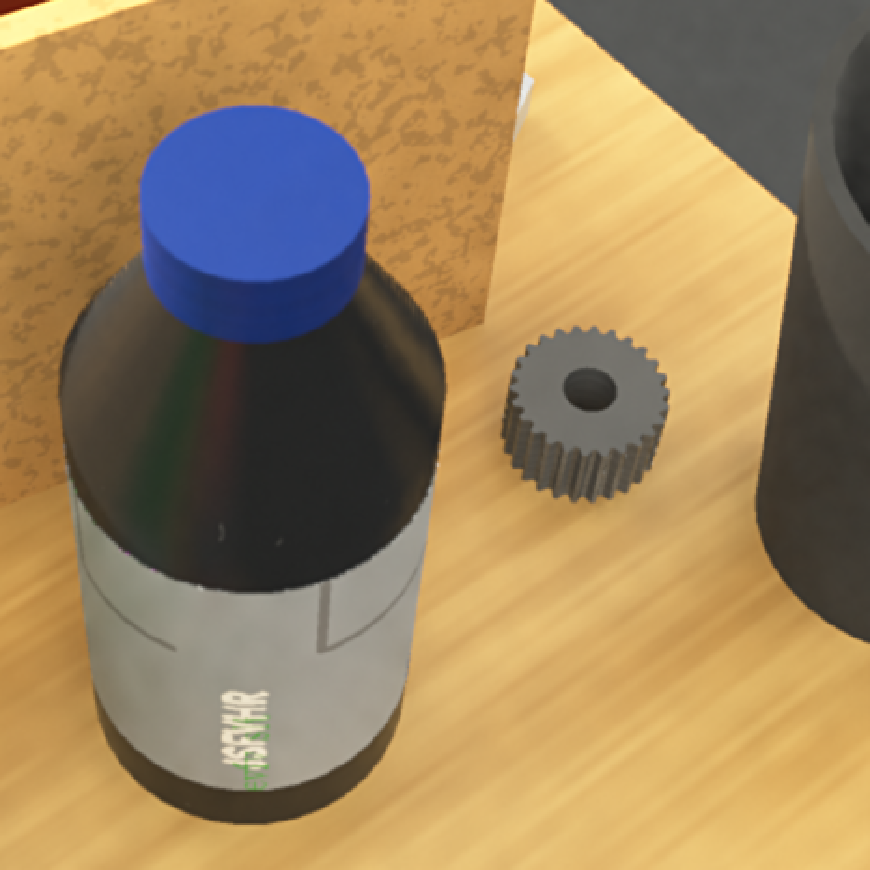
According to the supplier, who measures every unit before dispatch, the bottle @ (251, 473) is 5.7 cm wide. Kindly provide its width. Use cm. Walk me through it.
Actual size ≈ 5.7 cm (given)
No estimate is needed, so the answer is 5.7 cm.
